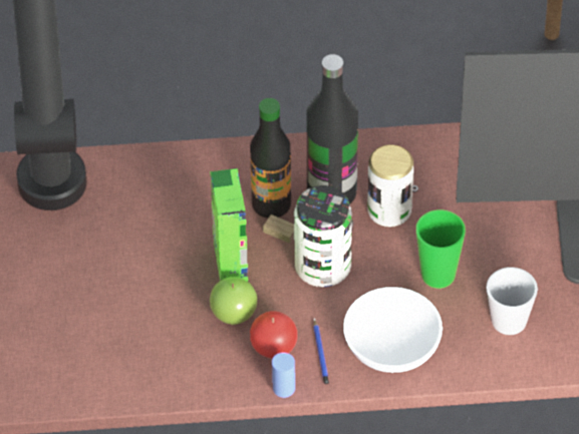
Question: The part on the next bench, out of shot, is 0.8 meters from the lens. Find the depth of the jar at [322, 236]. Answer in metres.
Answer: 4.14 meters

